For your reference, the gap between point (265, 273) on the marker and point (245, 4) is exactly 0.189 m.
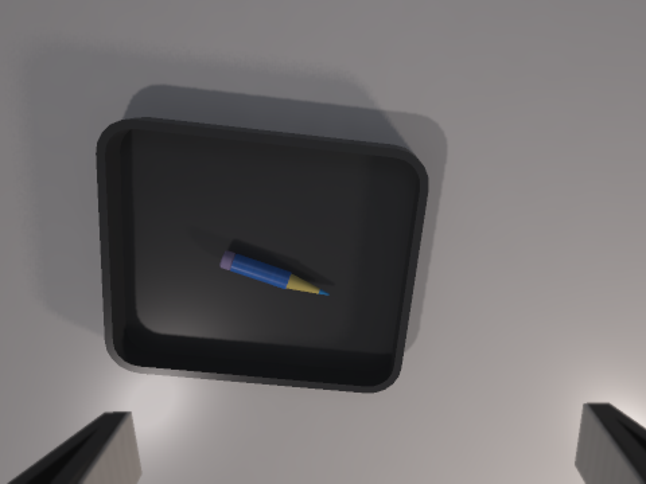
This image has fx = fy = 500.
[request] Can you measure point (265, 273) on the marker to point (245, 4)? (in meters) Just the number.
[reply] 0.189
